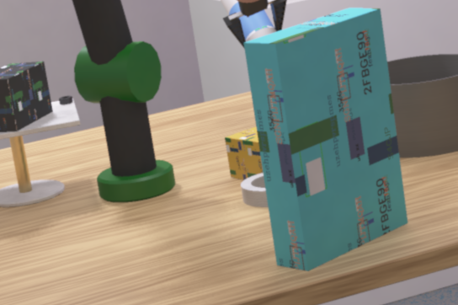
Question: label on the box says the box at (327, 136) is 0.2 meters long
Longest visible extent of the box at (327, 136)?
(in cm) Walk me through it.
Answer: Physical size = 20.0 cm, as given
There's nothing to calculate: the length is 20.0 cm.
